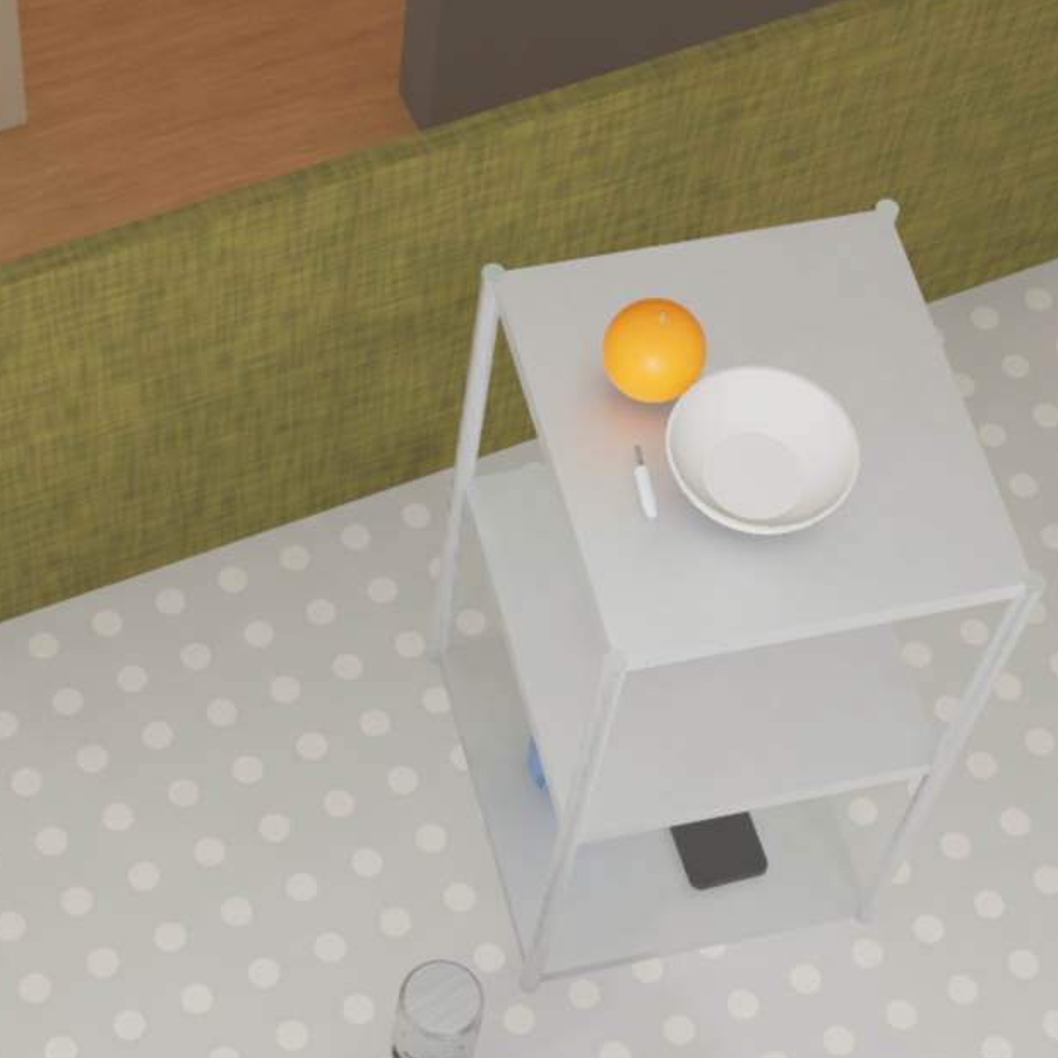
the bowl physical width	0.13 m
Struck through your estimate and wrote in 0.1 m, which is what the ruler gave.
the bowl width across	0.1 m
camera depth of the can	1.72 m
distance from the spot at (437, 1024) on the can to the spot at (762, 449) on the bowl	0.42 m
